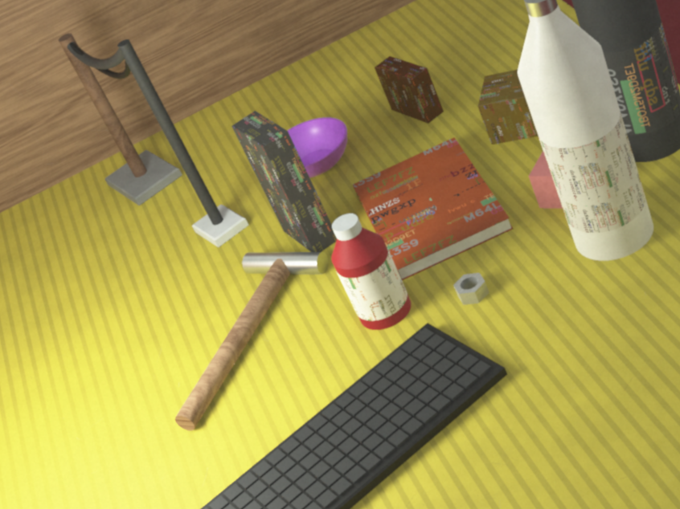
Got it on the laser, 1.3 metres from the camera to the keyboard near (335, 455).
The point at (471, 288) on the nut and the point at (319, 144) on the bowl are 0.4 metres apart.
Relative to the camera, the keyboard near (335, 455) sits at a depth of 1.3 metres.
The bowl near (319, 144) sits 1.8 metres from the camera.
